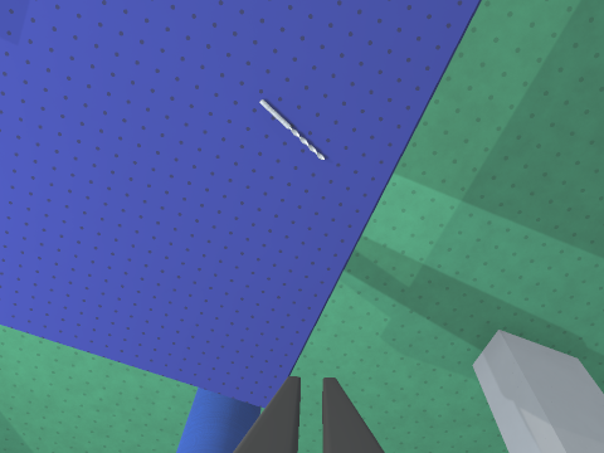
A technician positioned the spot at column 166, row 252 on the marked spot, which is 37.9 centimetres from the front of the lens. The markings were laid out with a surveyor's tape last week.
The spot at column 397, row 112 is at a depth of 32.2 centimetres.
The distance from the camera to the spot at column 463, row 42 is 105.6 centimetres.
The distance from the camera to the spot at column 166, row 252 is 37.9 centimetres.
